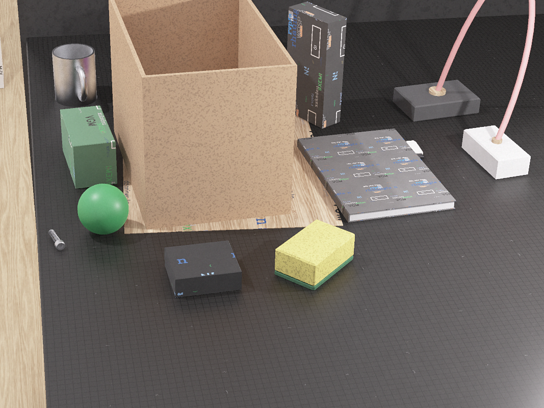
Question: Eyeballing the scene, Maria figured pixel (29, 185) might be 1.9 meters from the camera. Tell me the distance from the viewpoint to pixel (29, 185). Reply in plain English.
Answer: I'd say 3.31 meters.

